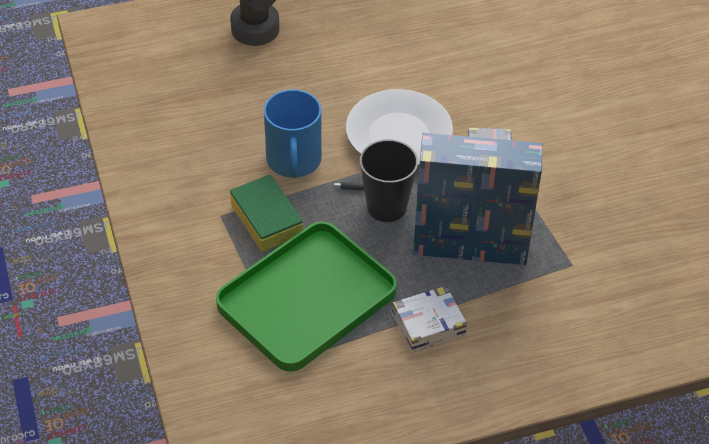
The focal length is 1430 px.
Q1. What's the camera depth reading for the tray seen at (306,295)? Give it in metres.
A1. About 2.08 m

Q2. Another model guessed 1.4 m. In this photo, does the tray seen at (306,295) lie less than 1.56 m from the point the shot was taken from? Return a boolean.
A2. False

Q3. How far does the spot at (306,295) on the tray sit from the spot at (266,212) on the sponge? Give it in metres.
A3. About 0.15 m

